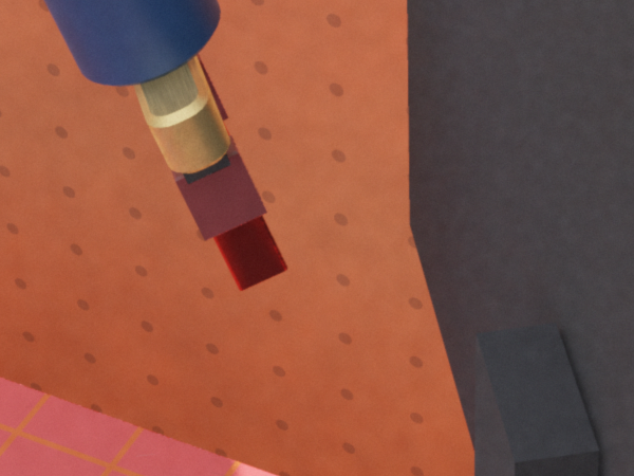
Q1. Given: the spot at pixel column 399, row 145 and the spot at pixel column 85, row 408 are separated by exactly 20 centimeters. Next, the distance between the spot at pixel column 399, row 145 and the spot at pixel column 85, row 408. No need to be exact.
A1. 20 centimeters

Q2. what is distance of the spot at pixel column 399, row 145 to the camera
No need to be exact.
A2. ~119 centimeters

